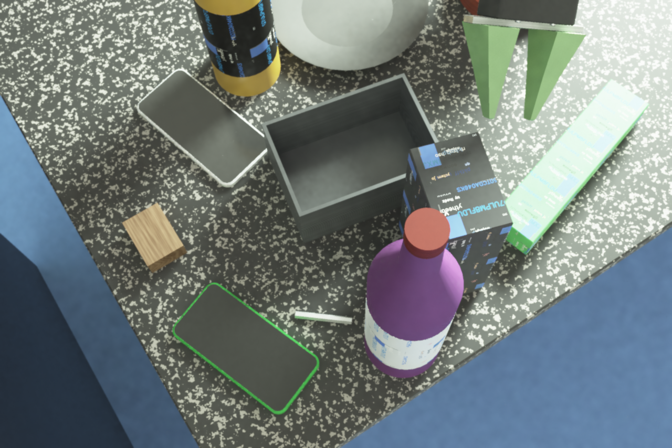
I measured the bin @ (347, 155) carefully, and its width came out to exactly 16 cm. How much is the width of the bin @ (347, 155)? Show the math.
Actual size = 16.0 cm (as stated)
Answer: 16.0 cm
